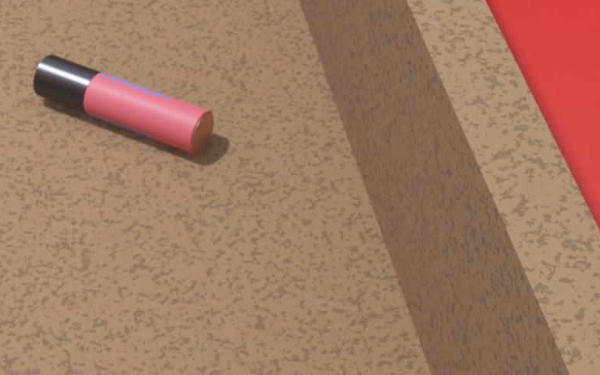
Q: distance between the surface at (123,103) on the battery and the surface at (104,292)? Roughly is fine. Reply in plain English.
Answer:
Around 5 centimeters.
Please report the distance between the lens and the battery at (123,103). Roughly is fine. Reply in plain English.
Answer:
Roughly 34 centimeters from the viewpoint.
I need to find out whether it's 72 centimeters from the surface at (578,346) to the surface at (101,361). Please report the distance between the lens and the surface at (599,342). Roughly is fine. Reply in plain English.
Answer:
Roughly 21 centimeters from the viewpoint.
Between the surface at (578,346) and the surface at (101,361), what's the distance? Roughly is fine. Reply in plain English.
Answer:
About 12 centimeters, straight-line.
